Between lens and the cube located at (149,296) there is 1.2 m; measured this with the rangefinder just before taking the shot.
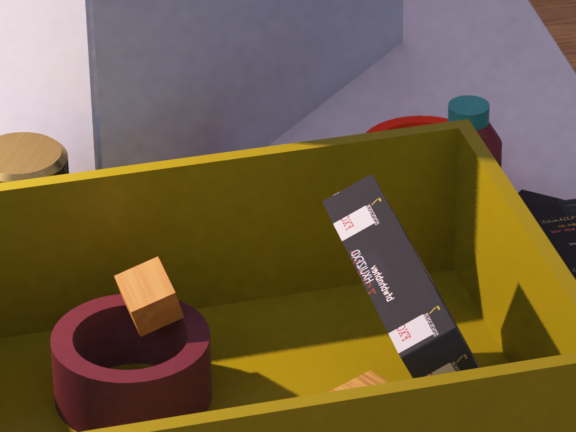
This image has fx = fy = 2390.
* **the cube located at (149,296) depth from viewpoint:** 1.2 m.
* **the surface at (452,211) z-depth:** 1.3 m.
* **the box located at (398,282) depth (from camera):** 1.13 m.
